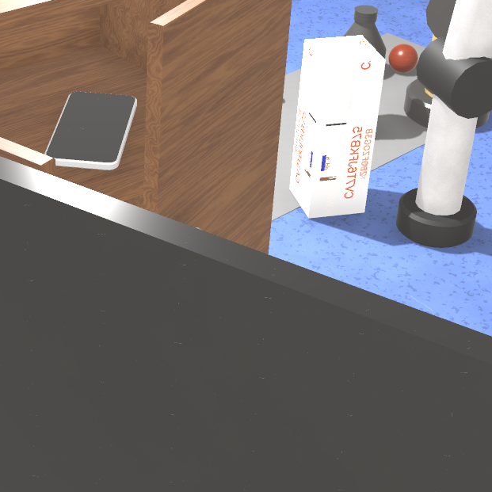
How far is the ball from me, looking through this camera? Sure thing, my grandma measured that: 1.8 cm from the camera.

I think there's been a mix-up: it looks like 1.83 m, not 1.8 cm.

